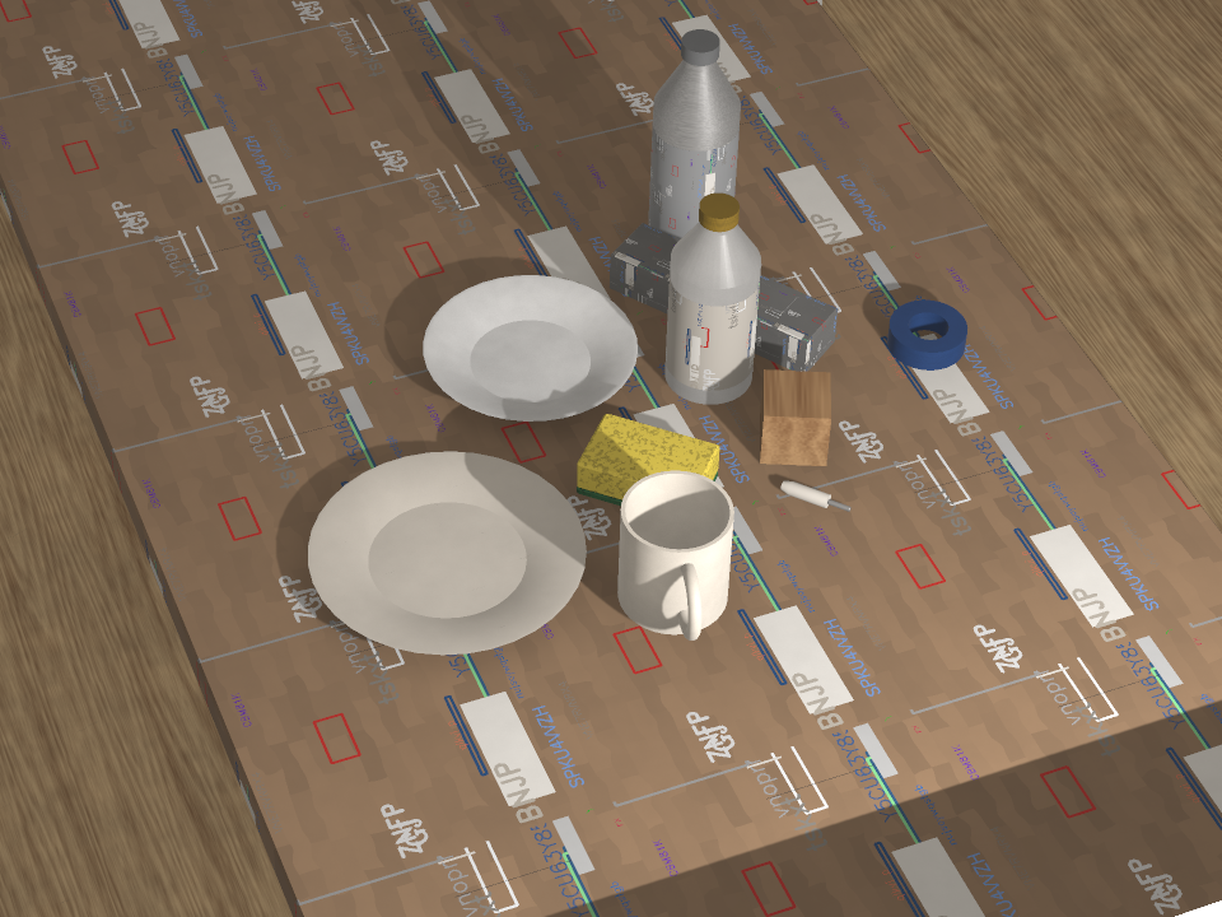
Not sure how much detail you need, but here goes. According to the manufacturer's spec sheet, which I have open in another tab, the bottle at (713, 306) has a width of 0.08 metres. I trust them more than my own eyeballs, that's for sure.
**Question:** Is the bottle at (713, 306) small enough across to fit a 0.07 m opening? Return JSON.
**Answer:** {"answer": false}

